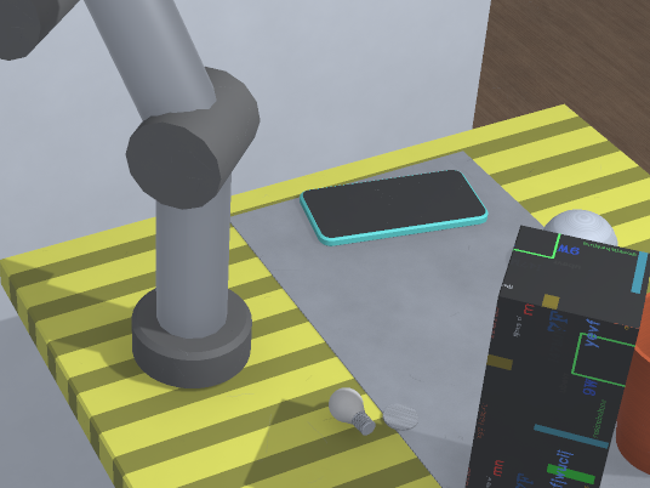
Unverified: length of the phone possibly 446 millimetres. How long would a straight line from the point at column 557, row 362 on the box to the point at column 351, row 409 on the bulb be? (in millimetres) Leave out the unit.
195
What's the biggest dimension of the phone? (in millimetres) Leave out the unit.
144
